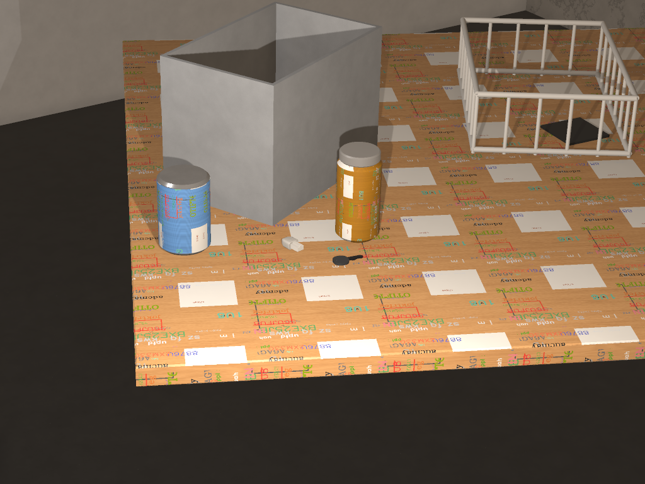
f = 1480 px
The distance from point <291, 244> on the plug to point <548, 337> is 0.4 meters.
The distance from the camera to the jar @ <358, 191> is 2.1 meters.
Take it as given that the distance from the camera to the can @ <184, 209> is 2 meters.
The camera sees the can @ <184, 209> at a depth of 2 meters.
